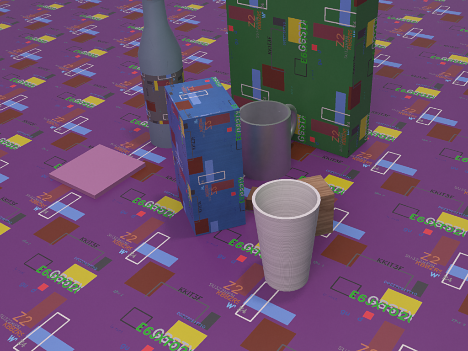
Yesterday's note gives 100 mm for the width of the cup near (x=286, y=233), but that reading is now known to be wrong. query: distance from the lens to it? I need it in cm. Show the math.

Actual span ≈ 5.8 cm
Edge pixels: (256, 230), (314, 239)
Apparent span = √((314 - 256)² + (239 - 230)²) = 59 px
Focal length ≈ 610 px
Depth = focal length × actual span / apparent span = 610 × 5.8 / 59 = 60.0 cm
